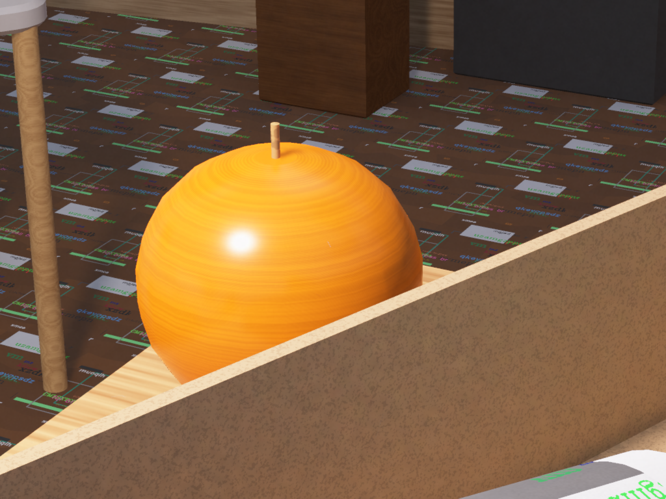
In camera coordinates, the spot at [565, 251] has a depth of 51.6 cm.
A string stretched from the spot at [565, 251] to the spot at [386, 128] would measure 248.4 cm.
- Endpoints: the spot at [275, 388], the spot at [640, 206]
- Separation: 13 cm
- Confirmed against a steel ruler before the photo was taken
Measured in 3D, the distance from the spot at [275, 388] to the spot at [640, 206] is 13 cm.
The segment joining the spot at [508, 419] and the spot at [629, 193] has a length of 226.5 cm.
